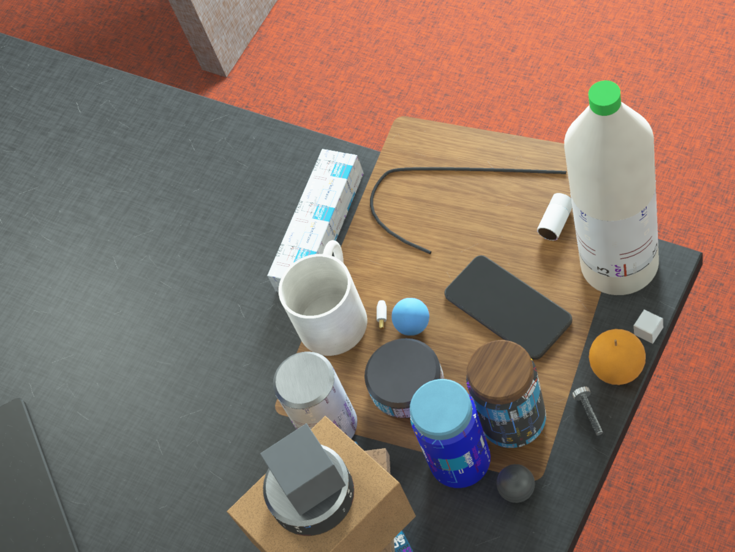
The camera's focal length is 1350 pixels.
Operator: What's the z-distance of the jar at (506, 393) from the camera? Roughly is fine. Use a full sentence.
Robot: The camera is separated from the jar at (506, 393) by 134 cm.
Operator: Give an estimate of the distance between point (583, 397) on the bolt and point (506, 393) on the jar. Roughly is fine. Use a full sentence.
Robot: The direct distance between point (583, 397) on the bolt and point (506, 393) on the jar works out to 14 cm.
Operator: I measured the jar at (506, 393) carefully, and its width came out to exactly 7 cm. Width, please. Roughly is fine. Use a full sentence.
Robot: The true width of the jar at (506, 393) is 7 cm.
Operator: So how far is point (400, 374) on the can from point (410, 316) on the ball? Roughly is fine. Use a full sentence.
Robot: A string stretched from point (400, 374) on the can to point (410, 316) on the ball would measure 7 cm.
